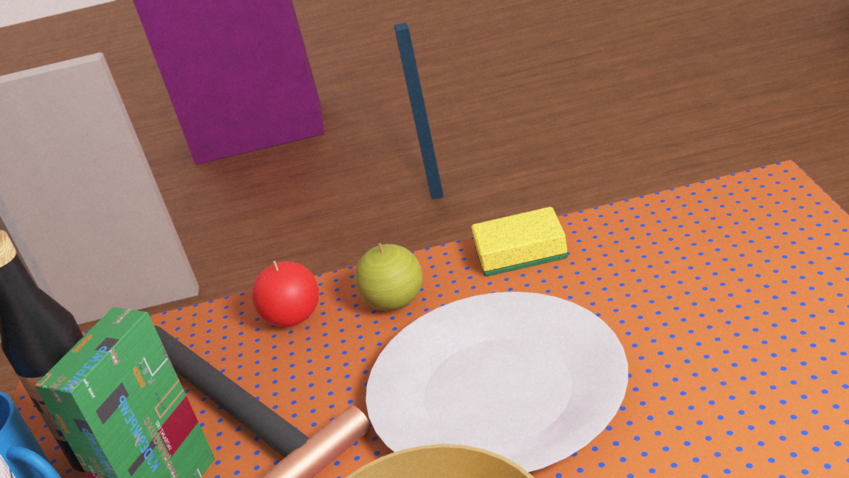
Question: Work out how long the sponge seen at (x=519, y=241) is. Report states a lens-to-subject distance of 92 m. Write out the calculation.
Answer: 92 m can't be right, so I'll go by the picture.
Depth ≈ 92.1 cm
Edges: (476, 251), (563, 231)
Apparent size = √((563 - 476)² + (251 - 231)²) = 89 px
Focal length ≈ 920 px
Real size = depth · apparent size / focal length = 92.1 · 89 / 920 = 8.9 cm
